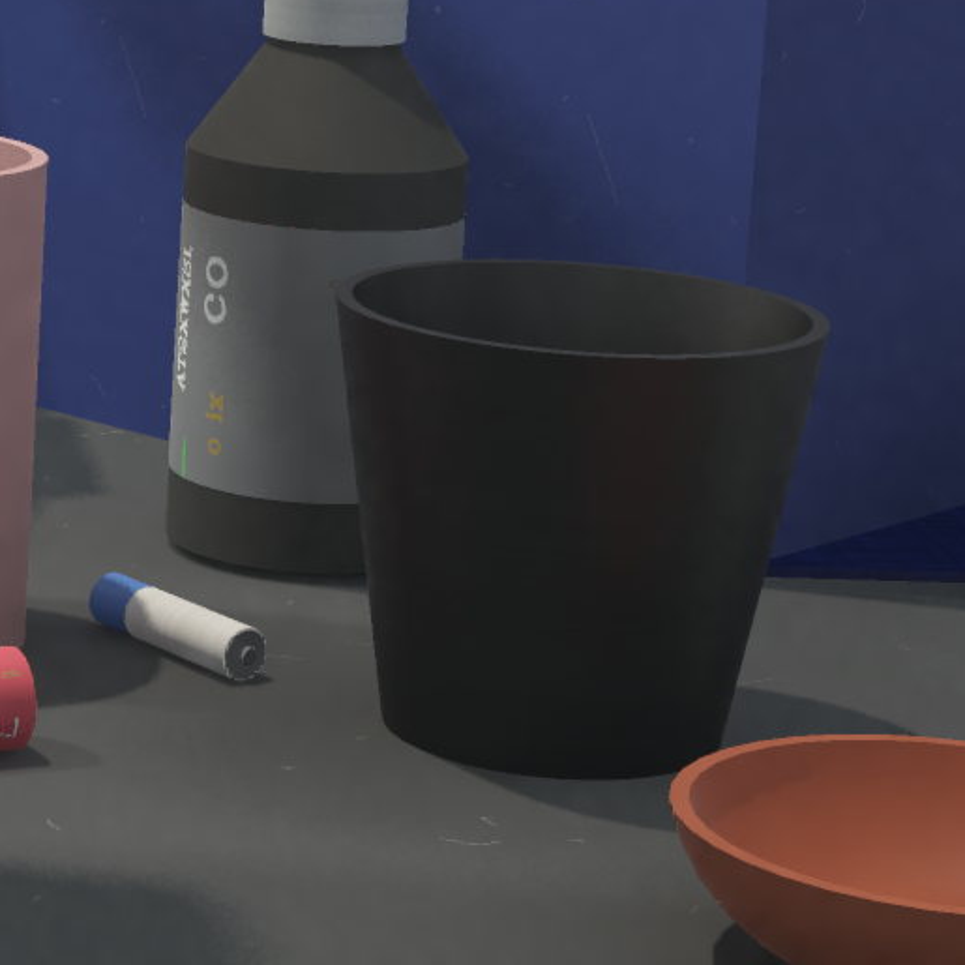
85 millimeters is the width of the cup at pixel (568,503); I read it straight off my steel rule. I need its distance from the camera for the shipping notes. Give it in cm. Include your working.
Actual size = 8.5 cm (as stated)
Endpoints: (358, 505), (775, 535)
Size in the image = √((775 − 358)² + (535 − 505)²) = 418 px
Focal length ≈ 3930 px
Depth = focal length × actual size / size in the image = 3930 × 8.5 / 418 = 79.9 cm
